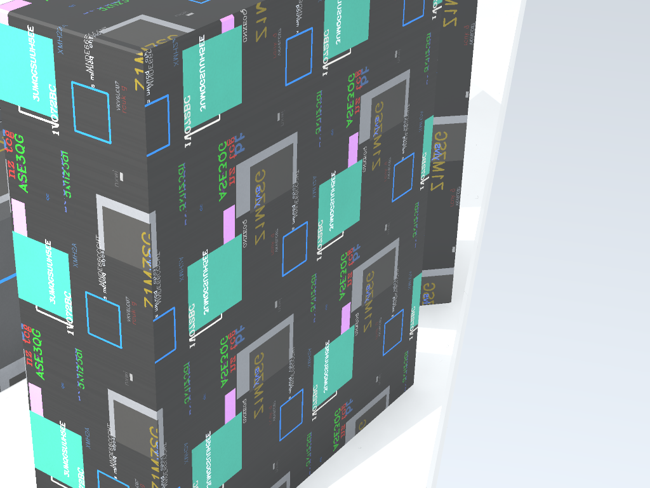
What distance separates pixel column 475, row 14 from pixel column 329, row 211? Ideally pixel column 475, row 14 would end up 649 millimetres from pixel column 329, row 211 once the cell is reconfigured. 151 millimetres
